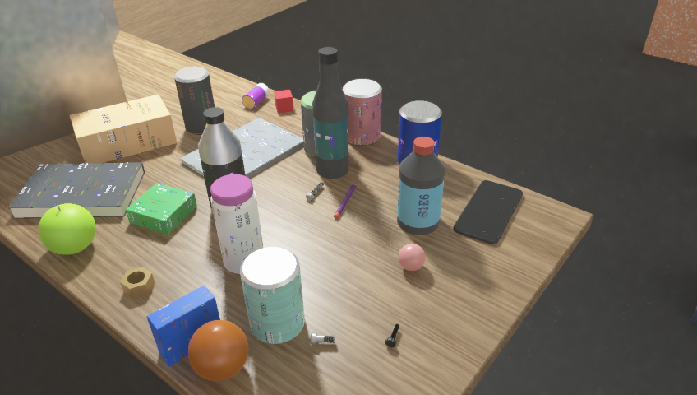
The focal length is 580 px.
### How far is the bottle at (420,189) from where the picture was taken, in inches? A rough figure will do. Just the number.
34

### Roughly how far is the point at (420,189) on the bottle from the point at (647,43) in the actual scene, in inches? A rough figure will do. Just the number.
122

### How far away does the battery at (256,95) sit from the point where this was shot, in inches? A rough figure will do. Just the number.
49

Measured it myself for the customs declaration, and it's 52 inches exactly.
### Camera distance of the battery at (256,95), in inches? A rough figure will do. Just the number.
52

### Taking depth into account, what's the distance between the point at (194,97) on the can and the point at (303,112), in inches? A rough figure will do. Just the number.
10

